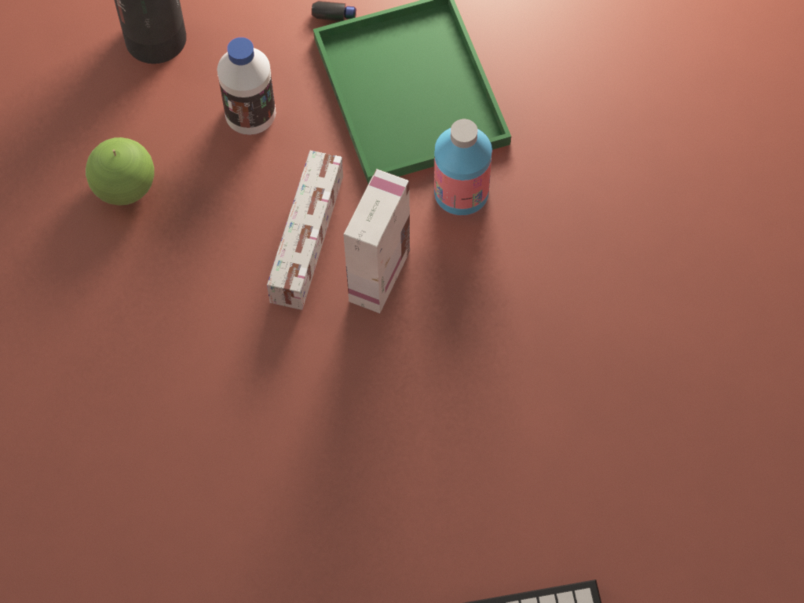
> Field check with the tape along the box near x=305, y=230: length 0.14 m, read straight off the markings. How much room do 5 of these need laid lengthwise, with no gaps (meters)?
0.7
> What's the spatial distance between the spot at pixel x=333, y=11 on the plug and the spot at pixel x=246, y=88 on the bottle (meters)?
0.15
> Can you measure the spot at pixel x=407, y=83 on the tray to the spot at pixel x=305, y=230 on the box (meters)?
0.19
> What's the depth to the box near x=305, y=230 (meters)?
1.5
